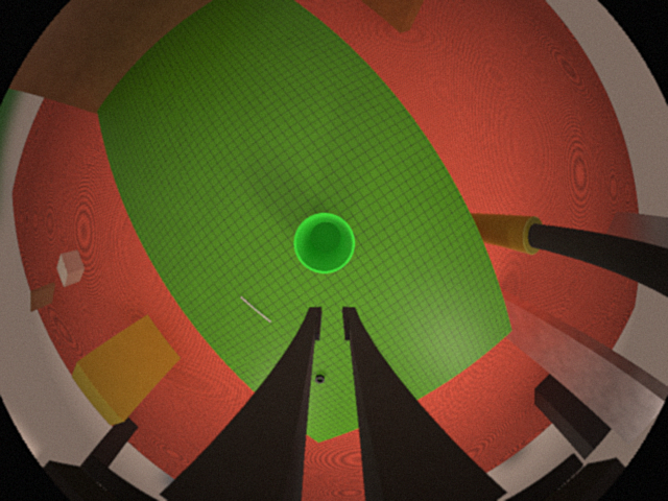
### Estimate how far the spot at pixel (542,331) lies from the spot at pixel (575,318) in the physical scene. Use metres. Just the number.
1.479

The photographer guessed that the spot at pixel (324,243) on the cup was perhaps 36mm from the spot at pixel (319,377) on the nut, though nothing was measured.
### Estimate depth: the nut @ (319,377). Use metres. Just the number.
0.43

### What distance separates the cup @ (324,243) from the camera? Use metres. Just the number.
0.389

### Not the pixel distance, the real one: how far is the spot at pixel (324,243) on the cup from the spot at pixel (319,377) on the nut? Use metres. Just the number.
0.285

